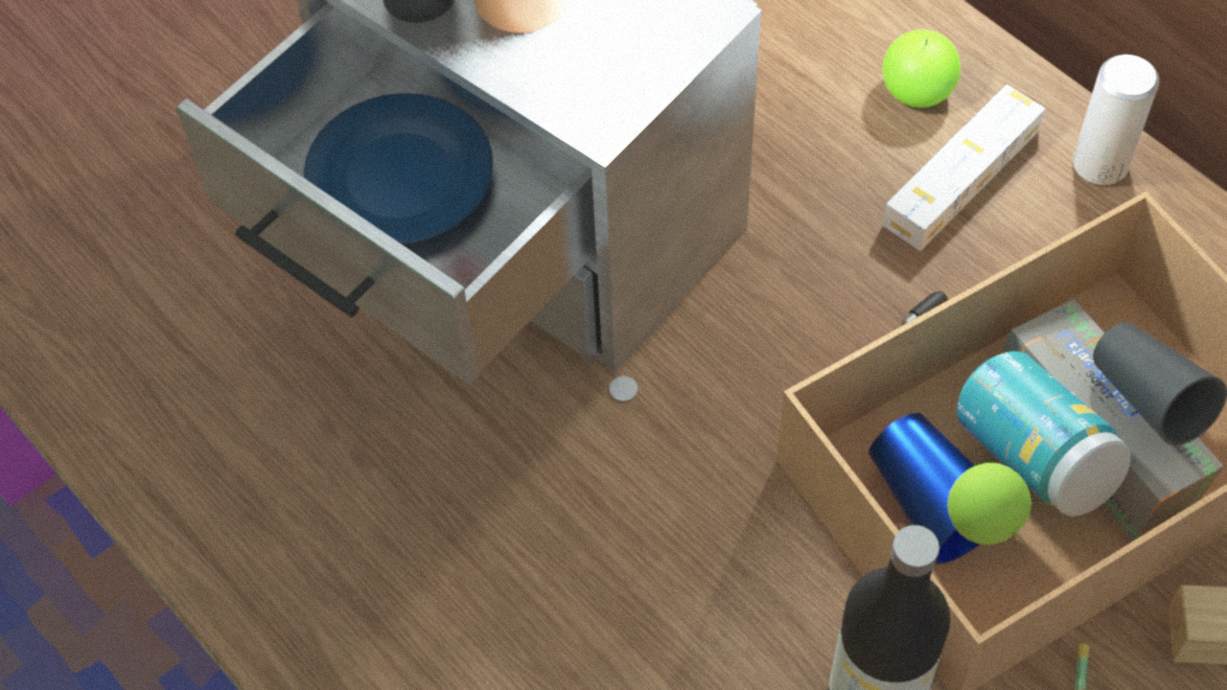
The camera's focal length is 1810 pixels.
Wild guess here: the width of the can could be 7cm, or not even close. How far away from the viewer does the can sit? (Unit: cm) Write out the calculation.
Actual span ≈ 5.2 cm
Endpoints: (1087, 110), (1142, 129)
Apparent span = √((1142 − 1087)² + (129 − 110)²) = 58 px
Depth = focal length × actual span ÷ apparent span = 1810 × 5.2 ÷ 58 = 162.3 cm
